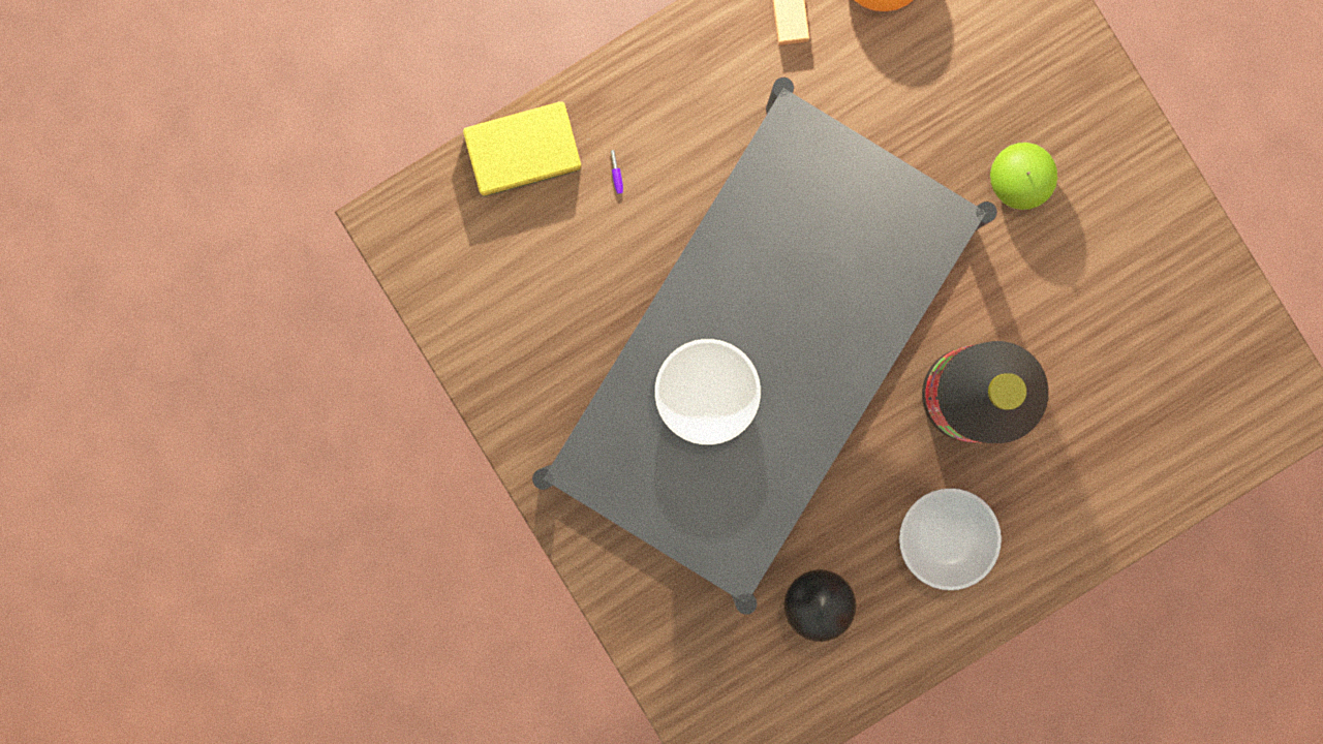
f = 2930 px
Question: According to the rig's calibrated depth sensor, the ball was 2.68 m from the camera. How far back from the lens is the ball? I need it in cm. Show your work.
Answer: Distance = 268.0 cm (given)
So the depth is 268.0 cm.
